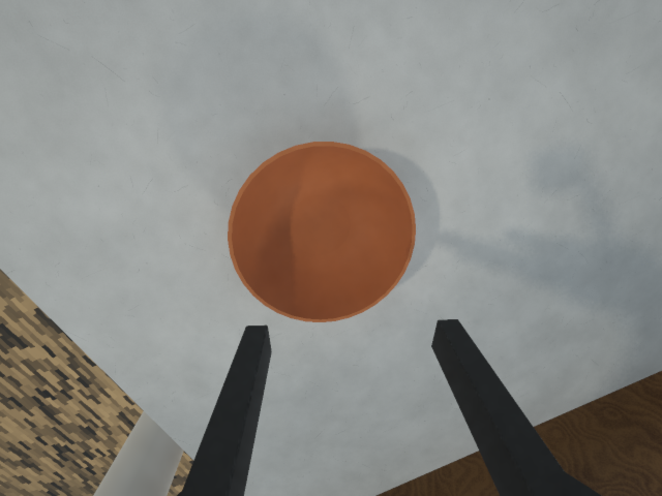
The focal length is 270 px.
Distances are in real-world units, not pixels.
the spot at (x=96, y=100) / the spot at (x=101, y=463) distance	164.5 cm
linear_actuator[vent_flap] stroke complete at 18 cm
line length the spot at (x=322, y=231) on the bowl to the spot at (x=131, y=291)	19.3 cm
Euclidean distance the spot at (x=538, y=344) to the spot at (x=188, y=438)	45.4 cm
